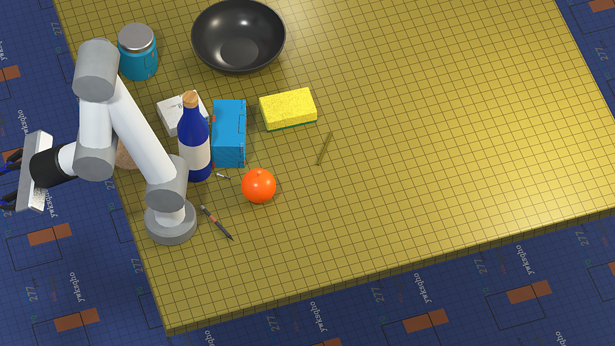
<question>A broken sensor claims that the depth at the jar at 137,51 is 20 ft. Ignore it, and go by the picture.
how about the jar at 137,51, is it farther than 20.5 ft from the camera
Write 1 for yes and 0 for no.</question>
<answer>0</answer>
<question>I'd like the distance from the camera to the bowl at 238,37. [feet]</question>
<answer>About 16.3 ft</answer>
